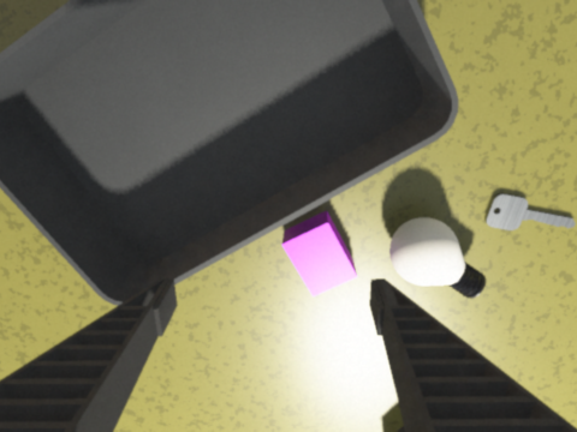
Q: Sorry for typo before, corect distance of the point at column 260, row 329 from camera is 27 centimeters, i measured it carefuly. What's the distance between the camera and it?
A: 27 centimeters
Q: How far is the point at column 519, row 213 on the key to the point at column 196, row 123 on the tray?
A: 18.5 centimeters
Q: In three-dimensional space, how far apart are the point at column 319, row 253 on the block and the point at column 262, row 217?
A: 4.1 centimeters
